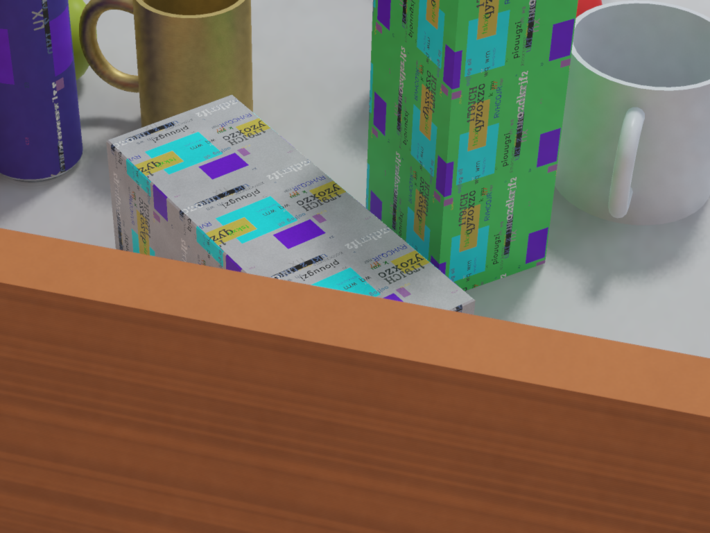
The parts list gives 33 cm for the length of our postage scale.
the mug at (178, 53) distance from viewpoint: 89 cm
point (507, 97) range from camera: 77.9 cm
